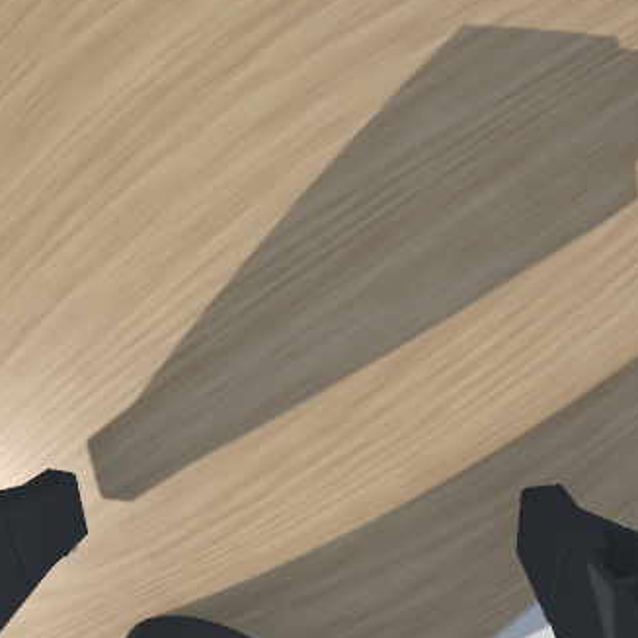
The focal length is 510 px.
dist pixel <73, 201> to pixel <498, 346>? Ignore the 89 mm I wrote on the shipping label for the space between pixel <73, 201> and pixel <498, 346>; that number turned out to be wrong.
104 mm
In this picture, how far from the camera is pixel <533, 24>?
93 mm
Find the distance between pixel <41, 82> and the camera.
108 mm
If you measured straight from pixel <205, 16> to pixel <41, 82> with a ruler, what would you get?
46 mm
